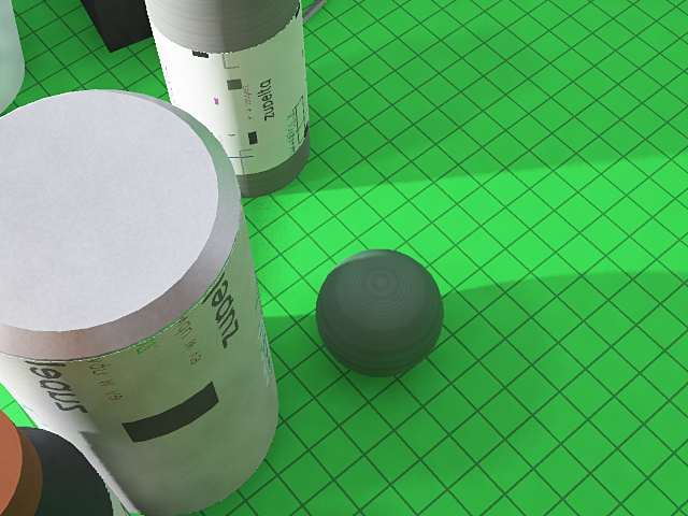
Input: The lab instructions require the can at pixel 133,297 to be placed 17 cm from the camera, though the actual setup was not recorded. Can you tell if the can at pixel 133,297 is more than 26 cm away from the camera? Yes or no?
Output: No.
